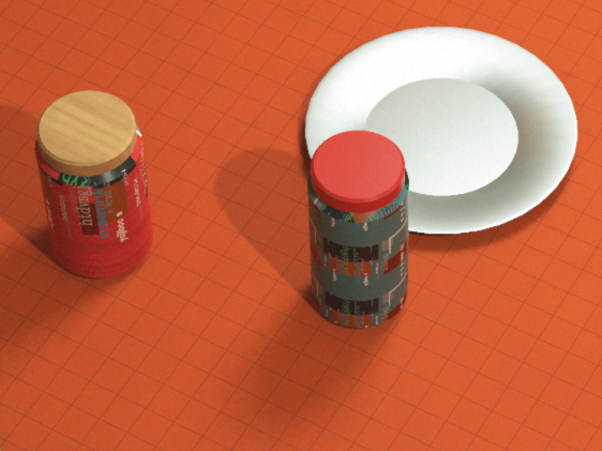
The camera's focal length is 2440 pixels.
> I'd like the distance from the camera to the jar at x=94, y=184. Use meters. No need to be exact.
1.7
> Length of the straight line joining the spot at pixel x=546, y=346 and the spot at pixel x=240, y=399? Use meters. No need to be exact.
0.2
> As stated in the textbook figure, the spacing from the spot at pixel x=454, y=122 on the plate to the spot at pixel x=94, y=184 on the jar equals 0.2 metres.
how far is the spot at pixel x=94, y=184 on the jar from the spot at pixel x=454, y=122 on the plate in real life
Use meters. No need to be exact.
0.2
